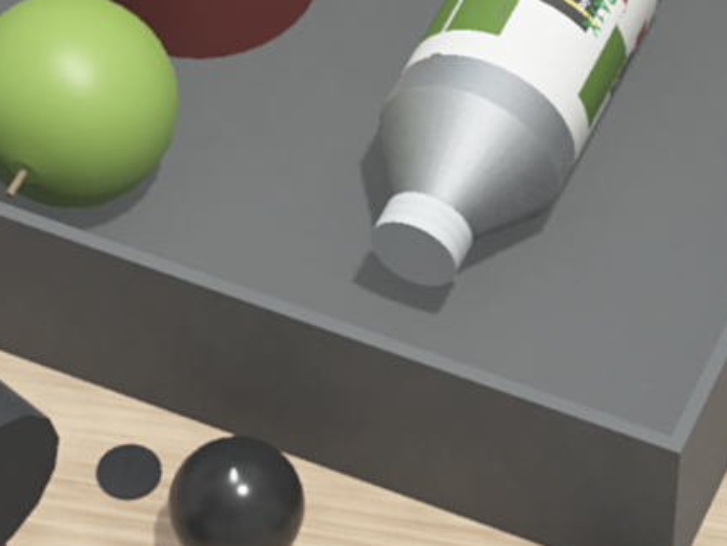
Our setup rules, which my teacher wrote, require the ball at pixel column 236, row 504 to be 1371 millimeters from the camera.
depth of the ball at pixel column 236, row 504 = 1267 millimeters
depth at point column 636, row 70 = 1418 millimeters
